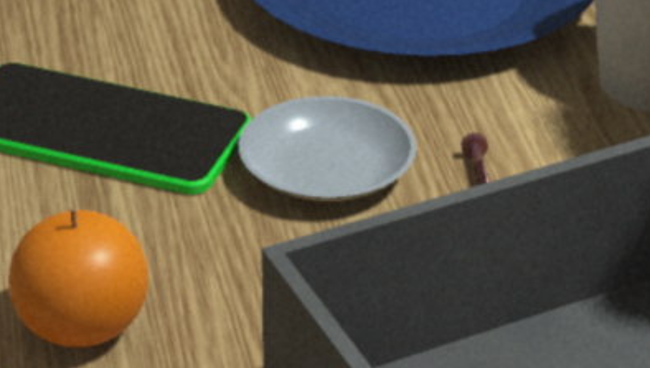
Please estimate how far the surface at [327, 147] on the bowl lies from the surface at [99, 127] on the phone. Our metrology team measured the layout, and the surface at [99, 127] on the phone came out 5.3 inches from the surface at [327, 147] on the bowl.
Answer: 5.3 inches
